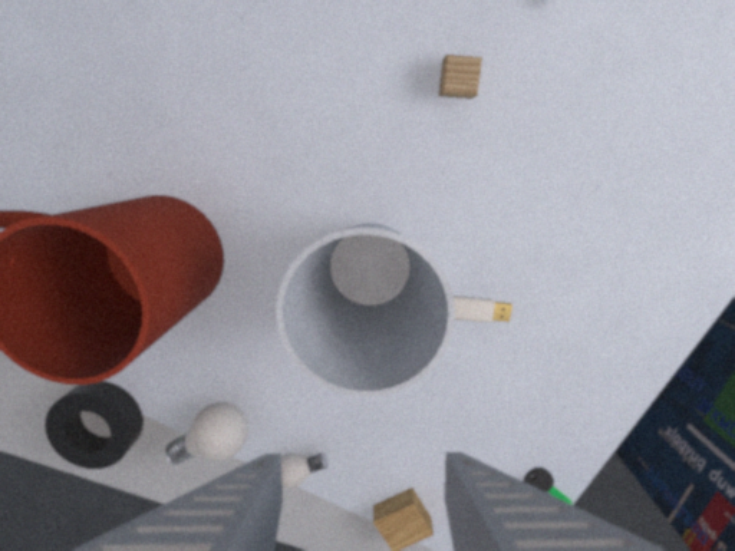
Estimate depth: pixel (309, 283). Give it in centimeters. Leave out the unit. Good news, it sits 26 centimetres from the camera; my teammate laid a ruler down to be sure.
26
